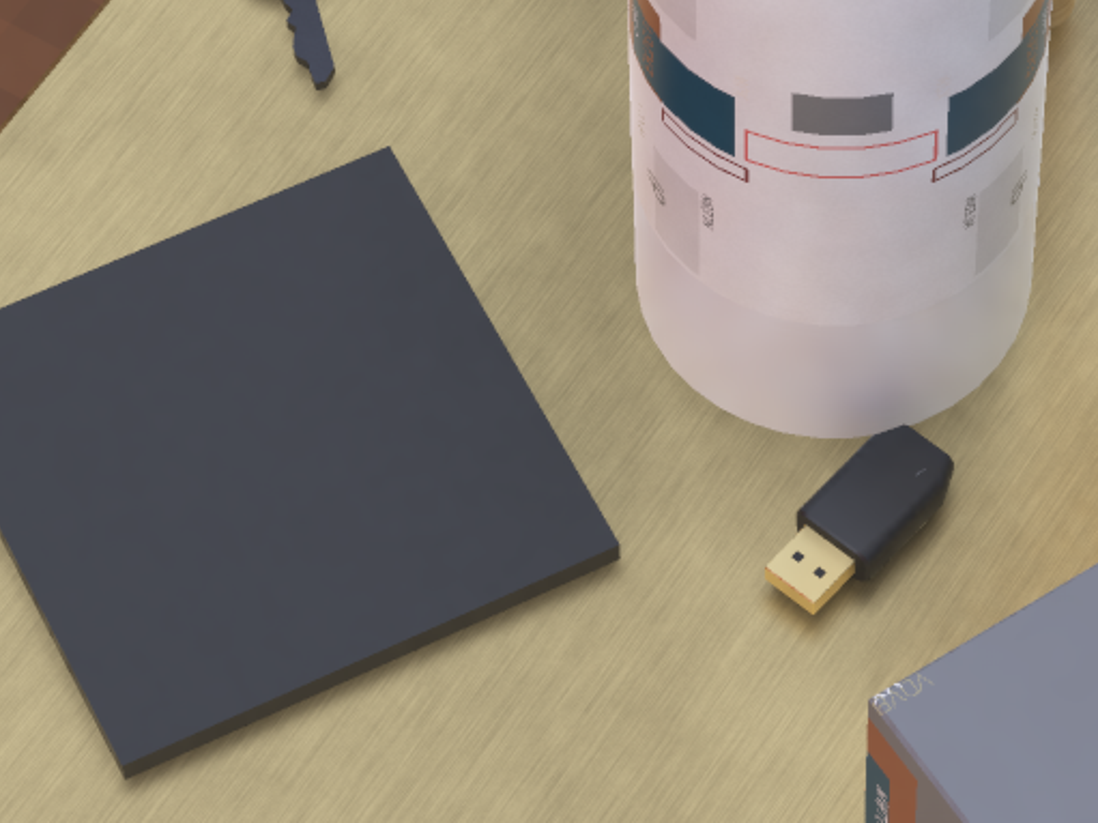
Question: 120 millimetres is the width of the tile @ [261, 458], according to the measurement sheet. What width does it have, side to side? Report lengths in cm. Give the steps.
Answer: Actual size = 12.0 cm (your figure)
There's nothing to calculate: the width is 12.0 cm.
